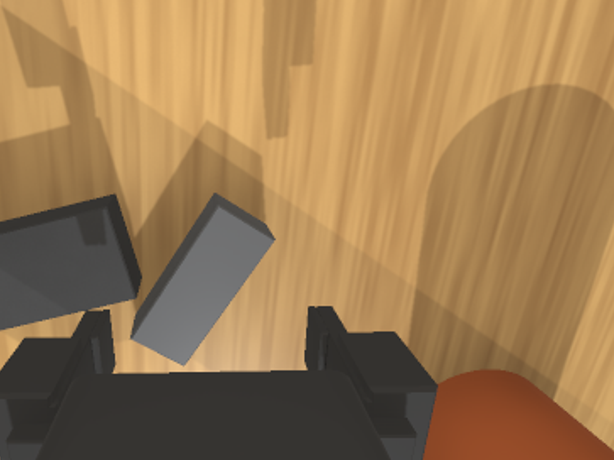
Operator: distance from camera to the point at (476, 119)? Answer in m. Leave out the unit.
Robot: 0.194
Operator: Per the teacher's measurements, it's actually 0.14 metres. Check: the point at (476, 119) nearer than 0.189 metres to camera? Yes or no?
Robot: Yes
